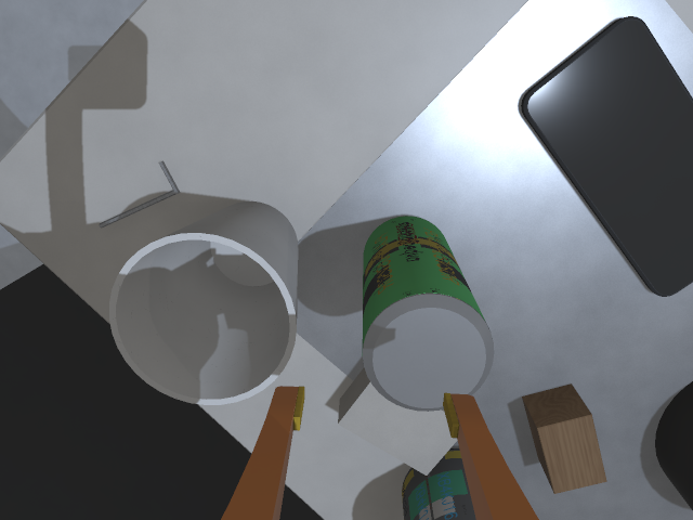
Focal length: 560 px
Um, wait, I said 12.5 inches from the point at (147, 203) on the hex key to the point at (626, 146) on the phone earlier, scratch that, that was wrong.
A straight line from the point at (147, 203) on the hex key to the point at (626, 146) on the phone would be 11.1 inches long.
